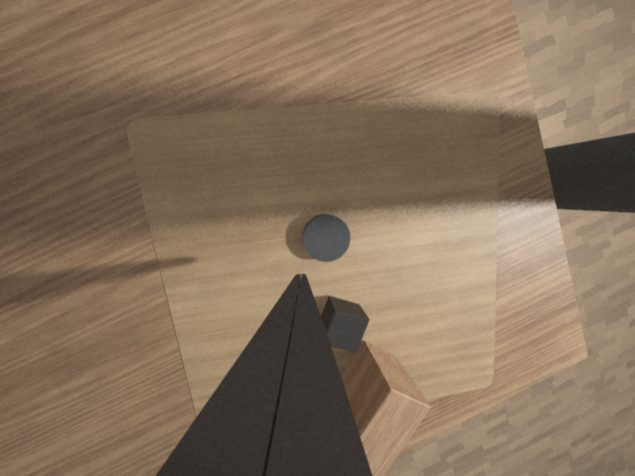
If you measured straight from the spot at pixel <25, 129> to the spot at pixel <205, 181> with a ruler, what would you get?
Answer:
Around 12.2 centimetres.
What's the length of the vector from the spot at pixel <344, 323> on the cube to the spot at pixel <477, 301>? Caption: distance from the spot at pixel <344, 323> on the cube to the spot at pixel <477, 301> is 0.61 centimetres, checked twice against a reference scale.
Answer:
Roughly 14.5 centimetres. The 0.61 centimetres figure must have the wrong number or unit.
